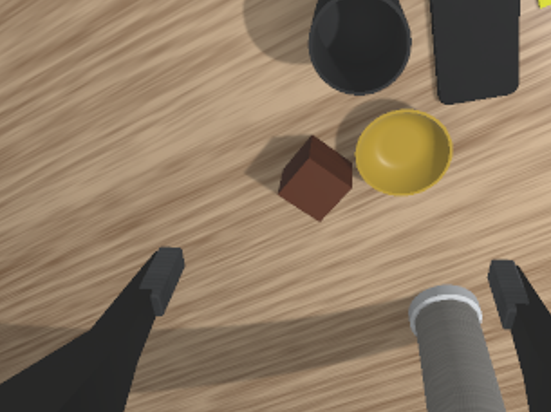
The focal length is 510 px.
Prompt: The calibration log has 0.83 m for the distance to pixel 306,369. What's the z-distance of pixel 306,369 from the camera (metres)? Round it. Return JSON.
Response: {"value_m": 0.83}

